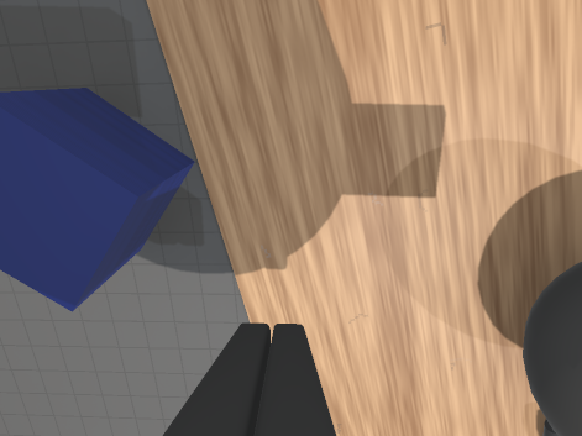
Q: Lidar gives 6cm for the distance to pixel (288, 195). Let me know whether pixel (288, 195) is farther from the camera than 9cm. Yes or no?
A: No.
